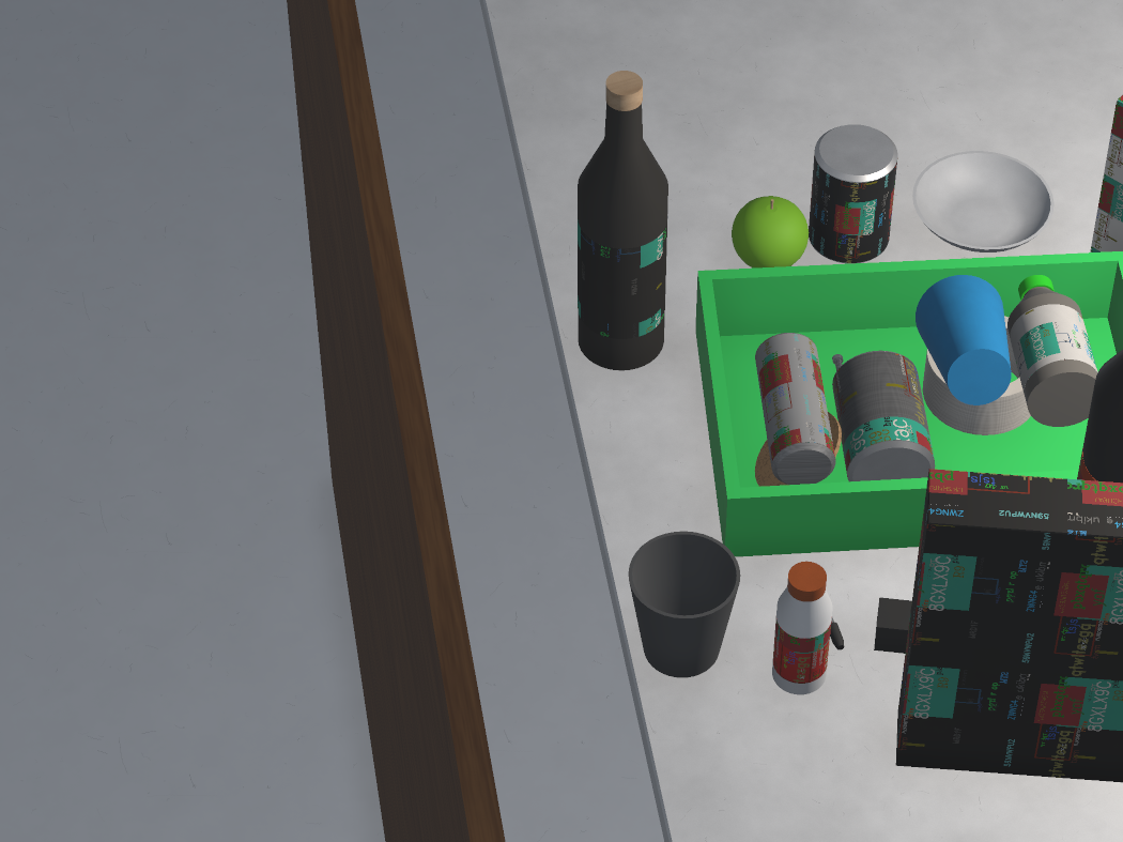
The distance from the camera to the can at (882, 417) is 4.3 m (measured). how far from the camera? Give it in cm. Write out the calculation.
Distance from the camera ~ 430.0 cm (given)
There's nothing to calculate: the depth is 430.0 cm.
